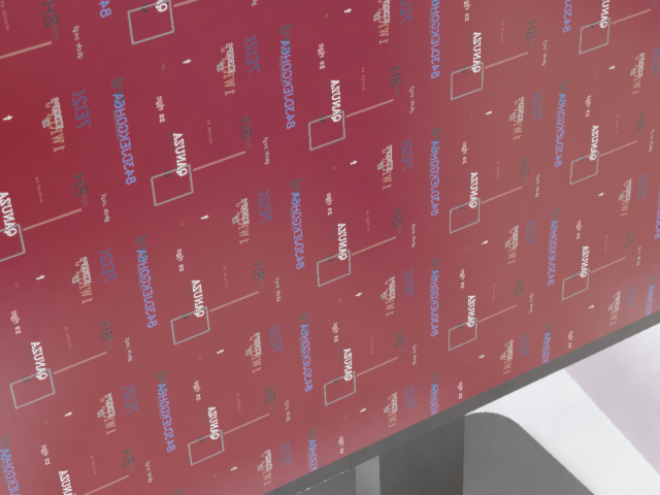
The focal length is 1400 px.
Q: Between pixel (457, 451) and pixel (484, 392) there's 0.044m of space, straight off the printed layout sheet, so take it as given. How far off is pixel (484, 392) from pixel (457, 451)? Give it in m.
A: 0.044 metres
